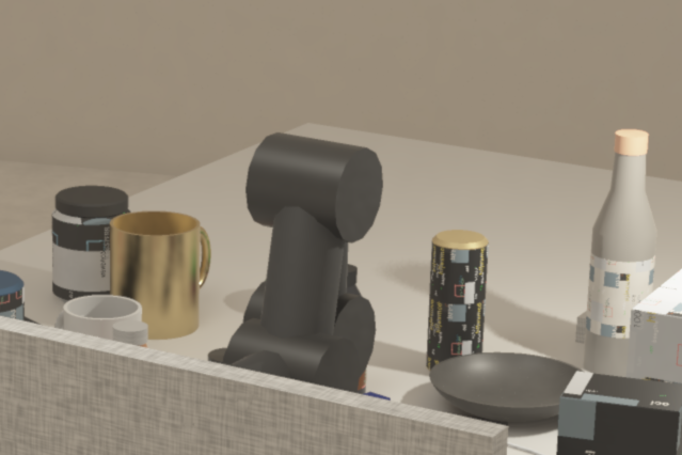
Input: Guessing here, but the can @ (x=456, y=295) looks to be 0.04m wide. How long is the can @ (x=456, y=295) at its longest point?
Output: 0.12m.
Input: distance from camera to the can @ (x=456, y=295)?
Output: 2.34m.
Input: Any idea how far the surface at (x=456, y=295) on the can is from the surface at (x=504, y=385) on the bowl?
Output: 0.1m.
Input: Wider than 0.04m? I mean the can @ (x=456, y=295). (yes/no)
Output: Yes.
